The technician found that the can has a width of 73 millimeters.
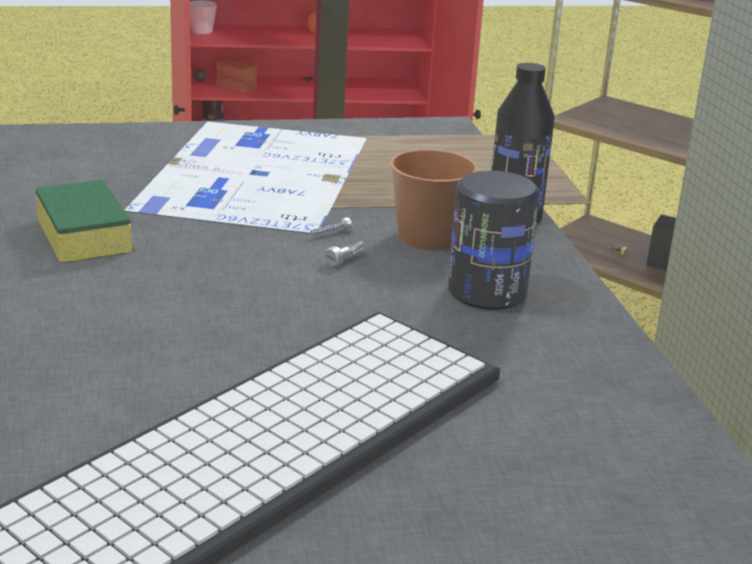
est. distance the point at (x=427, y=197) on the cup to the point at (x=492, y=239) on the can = 126 millimeters
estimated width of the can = 73 millimeters
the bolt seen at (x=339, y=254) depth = 1075 millimeters
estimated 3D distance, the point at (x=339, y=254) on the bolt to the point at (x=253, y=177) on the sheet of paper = 244 millimeters
